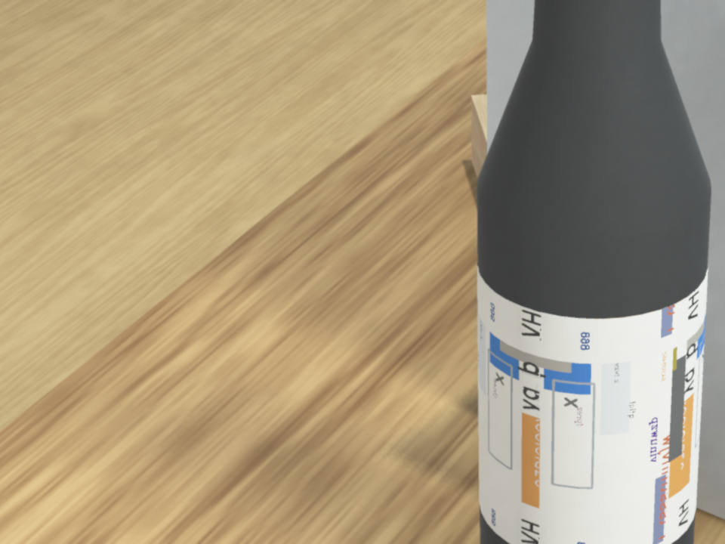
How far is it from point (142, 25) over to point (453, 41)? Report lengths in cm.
That's roughly 39.6 centimeters.
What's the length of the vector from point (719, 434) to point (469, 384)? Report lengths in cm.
About 11.4 centimeters, straight-line.
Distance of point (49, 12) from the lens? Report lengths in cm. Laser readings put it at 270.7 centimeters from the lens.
270.7 centimeters.
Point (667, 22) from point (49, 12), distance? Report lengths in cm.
I get 218.9 centimeters.
